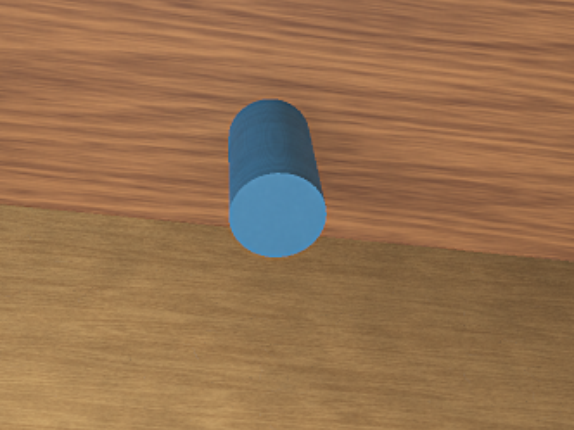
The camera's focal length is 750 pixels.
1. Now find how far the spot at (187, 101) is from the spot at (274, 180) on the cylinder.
~2.6 inches
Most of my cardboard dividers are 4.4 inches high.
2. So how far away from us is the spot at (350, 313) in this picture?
~28.6 inches
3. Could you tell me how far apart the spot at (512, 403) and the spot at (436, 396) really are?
~2.7 inches
